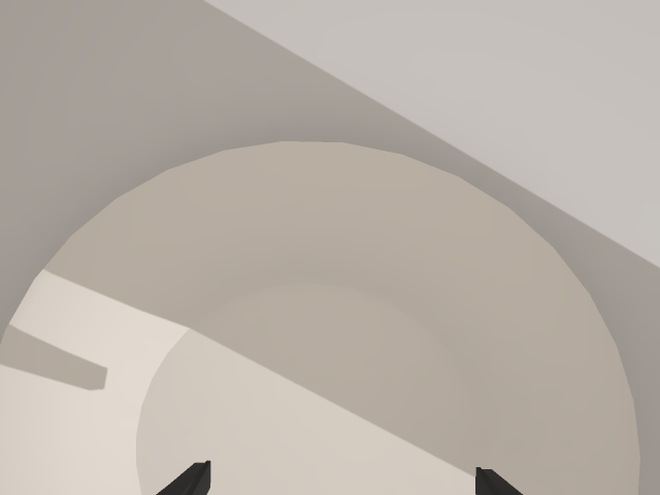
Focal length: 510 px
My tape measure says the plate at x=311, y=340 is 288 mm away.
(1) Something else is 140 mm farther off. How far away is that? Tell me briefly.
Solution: That would be 428 mm.
